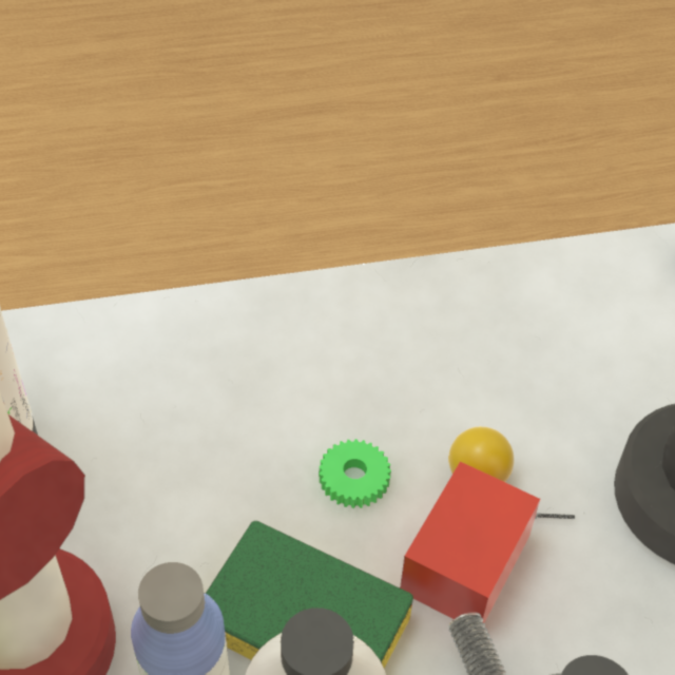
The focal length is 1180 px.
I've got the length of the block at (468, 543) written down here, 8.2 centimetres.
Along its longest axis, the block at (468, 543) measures 8.2 centimetres.
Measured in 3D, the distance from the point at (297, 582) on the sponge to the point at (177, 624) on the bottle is 13 centimetres.
